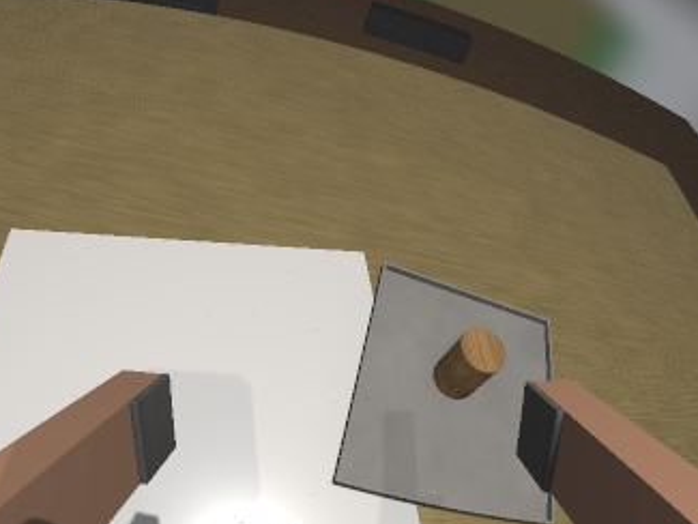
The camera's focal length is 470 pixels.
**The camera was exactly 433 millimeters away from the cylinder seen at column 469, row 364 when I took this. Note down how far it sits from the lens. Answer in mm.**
433 millimeters

